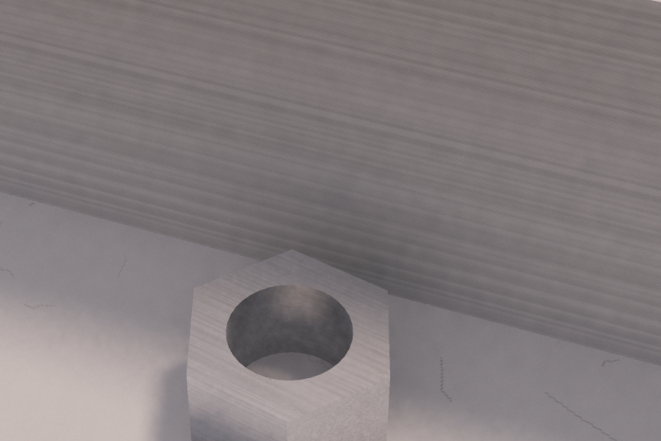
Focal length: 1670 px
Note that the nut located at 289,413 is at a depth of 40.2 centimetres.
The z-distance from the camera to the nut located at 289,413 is 40.2 centimetres.
